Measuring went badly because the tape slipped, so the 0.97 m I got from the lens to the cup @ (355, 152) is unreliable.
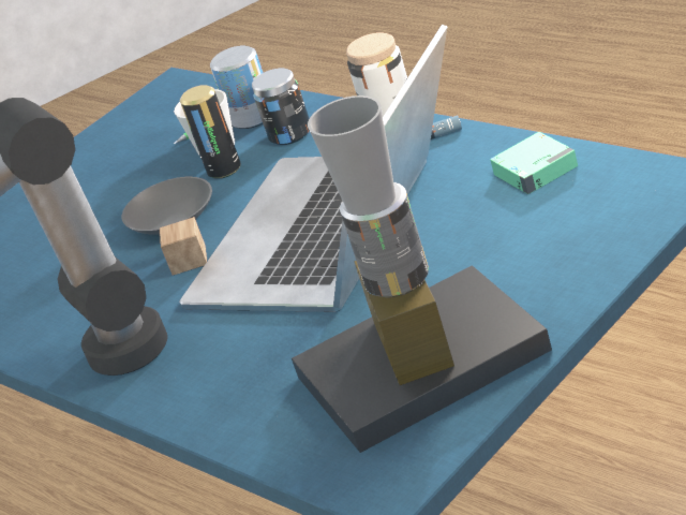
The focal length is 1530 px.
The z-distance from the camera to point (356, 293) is 1.93 m.
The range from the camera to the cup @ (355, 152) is 1.57 m.
